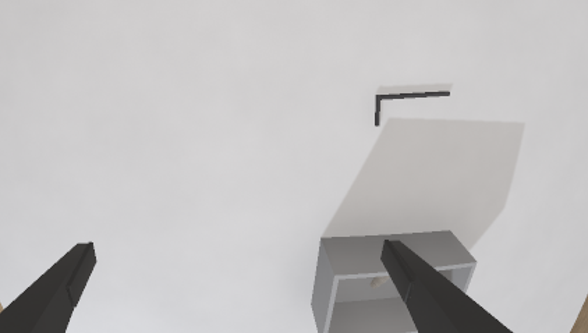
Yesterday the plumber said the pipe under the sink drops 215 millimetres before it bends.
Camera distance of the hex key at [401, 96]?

Somewhere near 242 millimetres.

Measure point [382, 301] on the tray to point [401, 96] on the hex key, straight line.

It comes to 160 millimetres.

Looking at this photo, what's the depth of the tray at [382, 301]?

Looks like 302 millimetres.

